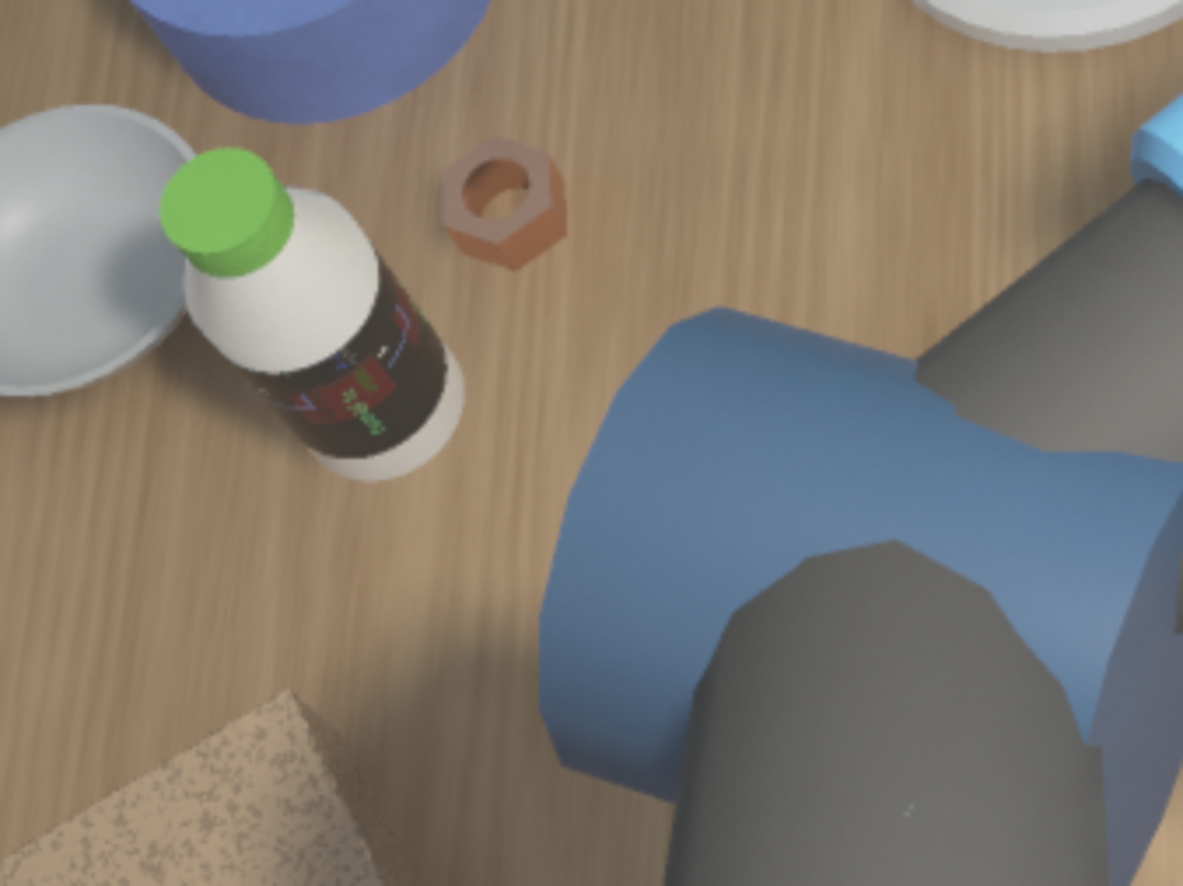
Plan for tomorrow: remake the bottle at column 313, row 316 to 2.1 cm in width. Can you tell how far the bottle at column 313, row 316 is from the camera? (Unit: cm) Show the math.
Physical size ≈ 4.8 cm
Edges: (238, 372), (377, 249)
Apparent size = √((377 - 238)² + (372 - 249)²) = 186 px
Focal length ≈ 2710 px
Distance from the camera = focal length × physical size / apparent size = 2710 × 4.8 / 186 = 69.9 cm
